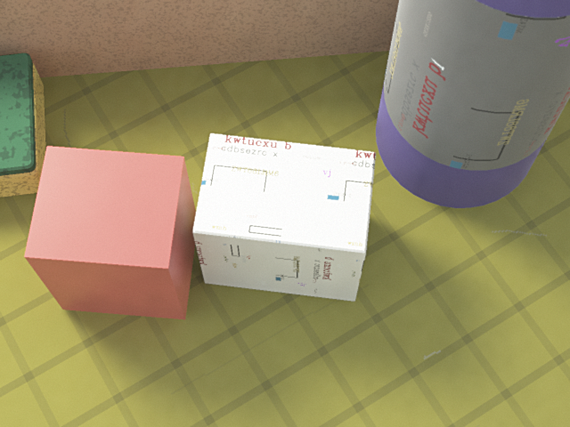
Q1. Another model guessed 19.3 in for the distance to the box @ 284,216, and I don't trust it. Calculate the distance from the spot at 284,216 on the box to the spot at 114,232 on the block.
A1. Roughly 2.6 in.

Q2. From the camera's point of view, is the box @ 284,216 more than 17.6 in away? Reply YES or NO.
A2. NO.

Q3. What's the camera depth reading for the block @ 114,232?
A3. Roughly 14 in.

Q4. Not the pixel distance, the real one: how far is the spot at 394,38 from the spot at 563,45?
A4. Roughly 3 in.

